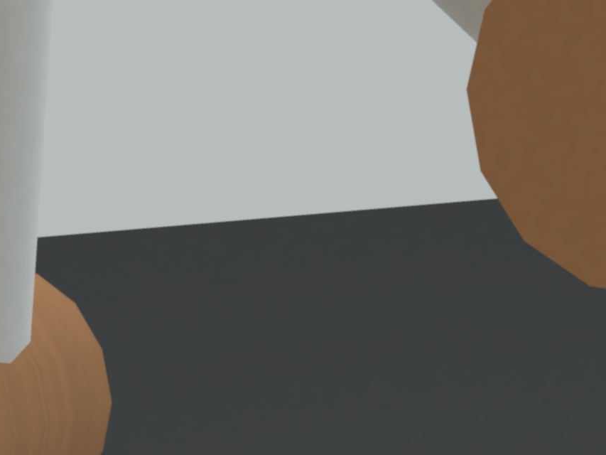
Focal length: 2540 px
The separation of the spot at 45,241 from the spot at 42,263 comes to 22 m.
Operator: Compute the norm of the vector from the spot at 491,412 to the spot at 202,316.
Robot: Approximately 81.2 cm.
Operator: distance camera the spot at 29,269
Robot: Approximately 83.4 cm.
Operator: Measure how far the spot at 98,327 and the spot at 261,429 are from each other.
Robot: Approximately 72.6 cm.
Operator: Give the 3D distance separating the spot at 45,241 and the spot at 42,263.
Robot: I think there's been a mix-up: it looks like 21.6 cm, not 22 m.
